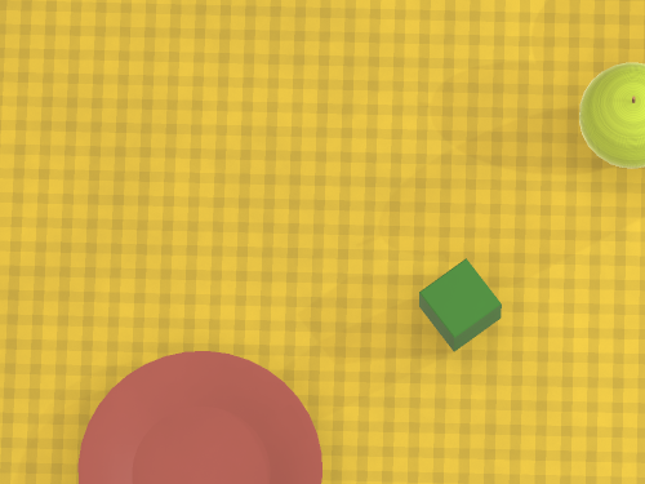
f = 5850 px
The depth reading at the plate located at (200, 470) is 4.41m.
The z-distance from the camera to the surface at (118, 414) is 4.41m.
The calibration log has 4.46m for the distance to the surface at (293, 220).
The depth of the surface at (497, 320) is 4.43m.
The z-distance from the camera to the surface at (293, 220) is 4.46m.
